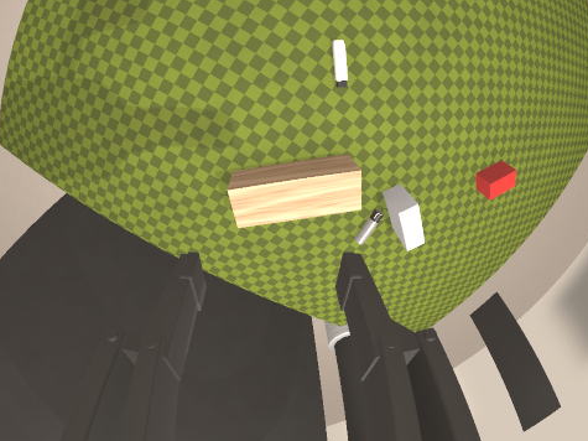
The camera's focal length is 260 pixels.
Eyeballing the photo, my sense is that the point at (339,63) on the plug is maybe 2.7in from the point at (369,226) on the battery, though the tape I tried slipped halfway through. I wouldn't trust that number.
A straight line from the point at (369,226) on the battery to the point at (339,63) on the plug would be 7.8in long.
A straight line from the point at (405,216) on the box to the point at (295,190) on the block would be 5.1in long.
